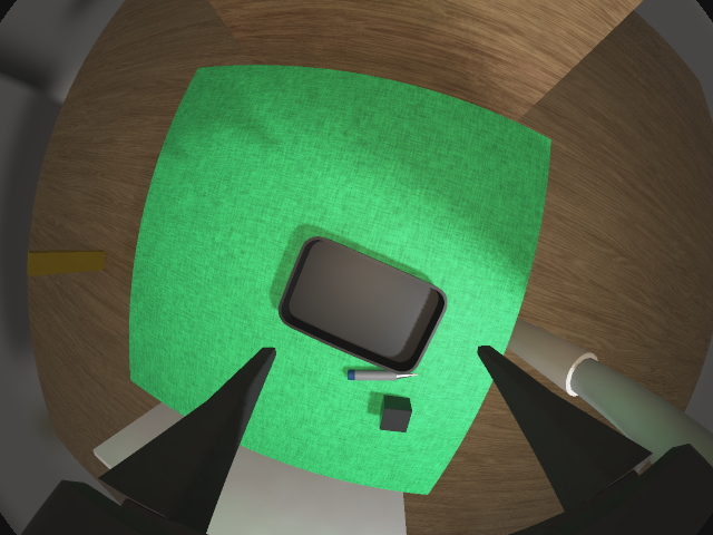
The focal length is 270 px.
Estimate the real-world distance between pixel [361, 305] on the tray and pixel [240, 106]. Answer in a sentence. Between pixel [361, 305] on the tray and pixel [240, 106], the distance is 40.5 centimeters.
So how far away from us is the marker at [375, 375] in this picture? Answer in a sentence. Along the camera's viewing axis, the marker at [375, 375] is 37.8 centimeters out.
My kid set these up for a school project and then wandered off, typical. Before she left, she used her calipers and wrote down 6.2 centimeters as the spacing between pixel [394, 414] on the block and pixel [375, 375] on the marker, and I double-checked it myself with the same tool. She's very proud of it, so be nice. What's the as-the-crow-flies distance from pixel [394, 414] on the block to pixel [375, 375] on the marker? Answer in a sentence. The 3D distance between pixel [394, 414] on the block and pixel [375, 375] on the marker comes to 6.2 centimeters.
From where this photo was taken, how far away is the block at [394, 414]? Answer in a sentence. The depth at the block at [394, 414] is 32.8 centimeters.
